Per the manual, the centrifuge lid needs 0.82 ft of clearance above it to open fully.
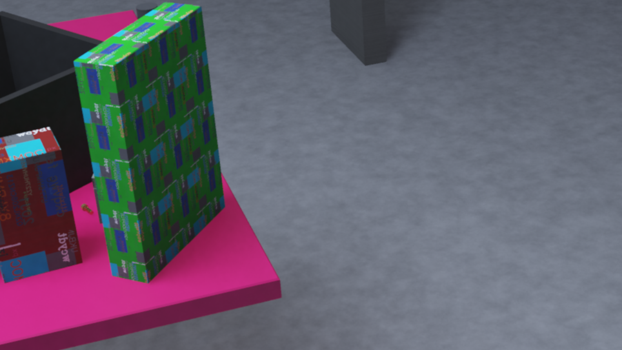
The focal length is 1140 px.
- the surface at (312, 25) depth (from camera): 15.2 ft
